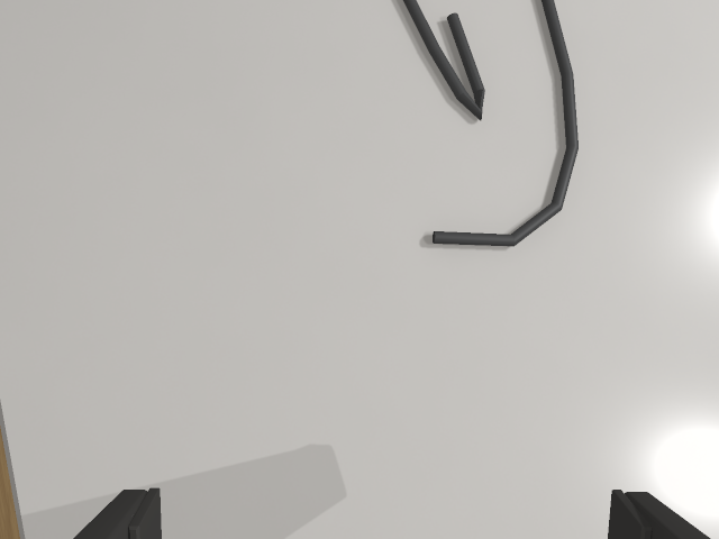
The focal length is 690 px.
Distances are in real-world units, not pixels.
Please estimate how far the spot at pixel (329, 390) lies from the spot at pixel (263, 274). ~4.1 cm
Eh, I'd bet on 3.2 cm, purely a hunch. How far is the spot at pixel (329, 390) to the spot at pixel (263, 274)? ~4.1 cm
